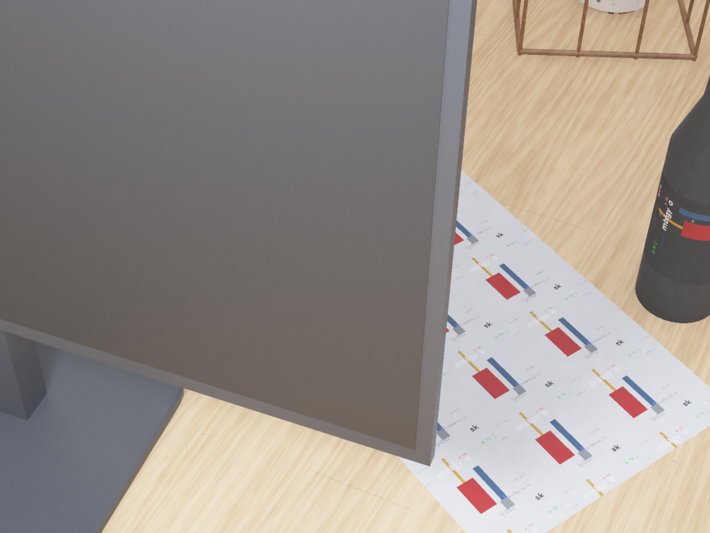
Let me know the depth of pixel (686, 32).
Roughly 1181 mm.
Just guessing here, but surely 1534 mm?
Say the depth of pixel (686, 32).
Roughly 1181 mm.
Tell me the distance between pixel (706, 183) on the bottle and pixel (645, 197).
Roughly 187 mm.
